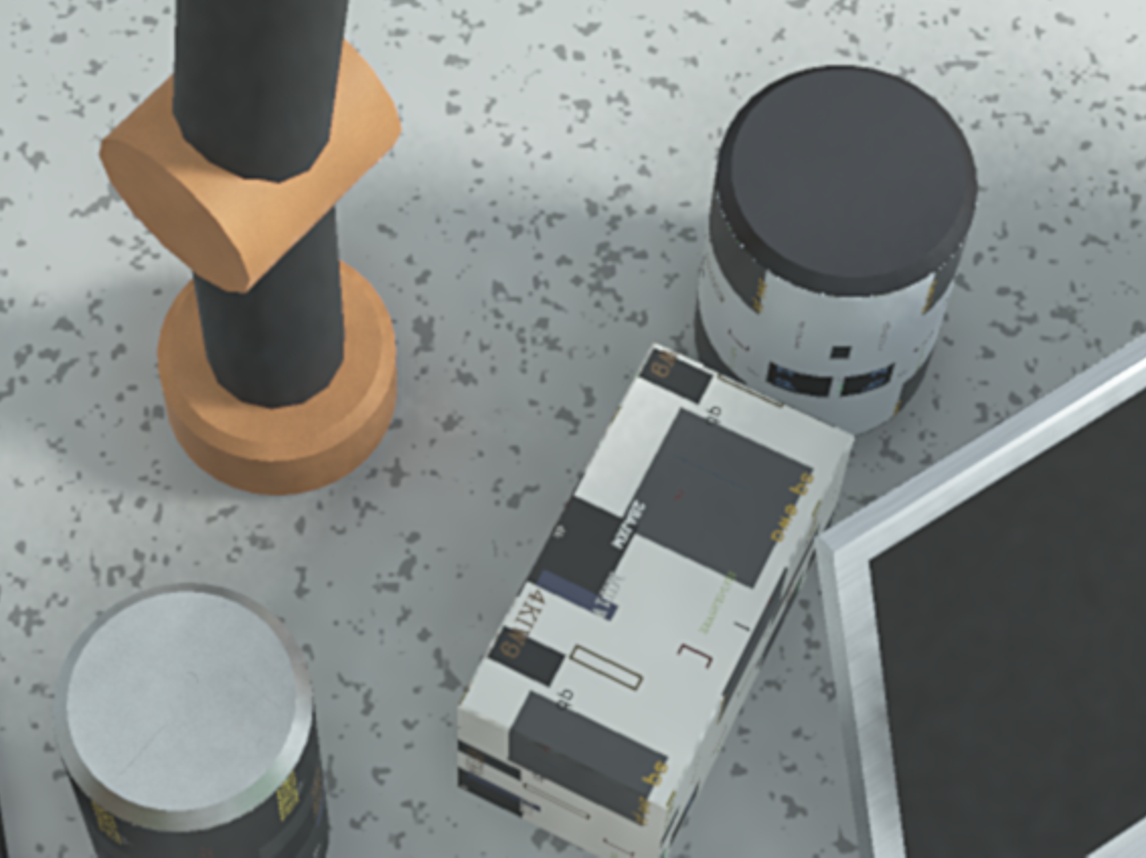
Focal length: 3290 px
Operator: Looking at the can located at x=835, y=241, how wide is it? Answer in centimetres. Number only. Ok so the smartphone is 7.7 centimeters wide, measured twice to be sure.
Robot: 7.2
